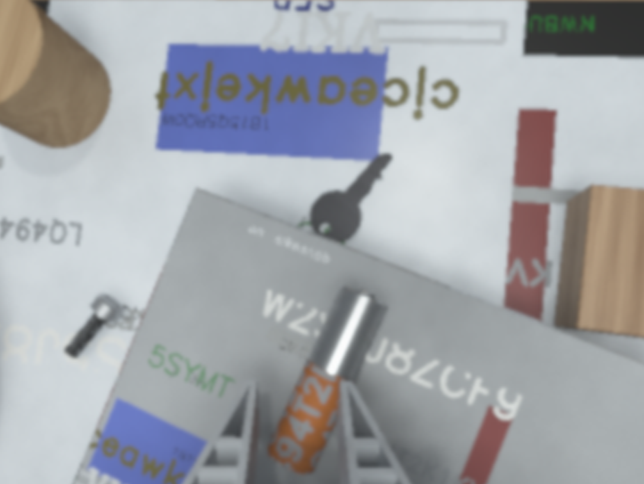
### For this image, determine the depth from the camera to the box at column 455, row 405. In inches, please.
5.8 inches.

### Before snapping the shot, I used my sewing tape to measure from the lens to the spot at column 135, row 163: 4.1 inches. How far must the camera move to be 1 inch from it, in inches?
3.1 inches.

